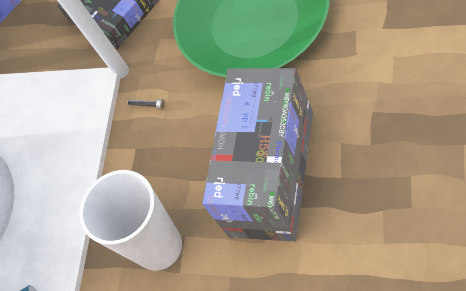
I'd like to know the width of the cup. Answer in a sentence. The span of the cup from edge to edge is 61 mm.
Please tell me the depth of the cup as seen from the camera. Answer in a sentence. The z-distance from the camera to the cup is 709 mm.
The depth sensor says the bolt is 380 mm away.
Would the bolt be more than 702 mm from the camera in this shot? No.
